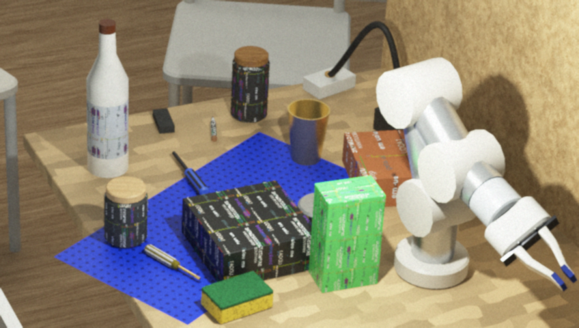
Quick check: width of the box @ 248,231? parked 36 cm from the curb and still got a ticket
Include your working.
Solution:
Distance from the camera ≈ 291.2 cm
Opposite edges: (191, 245), (310, 222)
Span in the image = √((310 − 191)² + (245 − 222)²) = 121 px
Focal length ≈ 1690 px
Physical span = distance from the camera × span in the image / focal length = 291.2 × 121 / 1690 = 20.8 cm
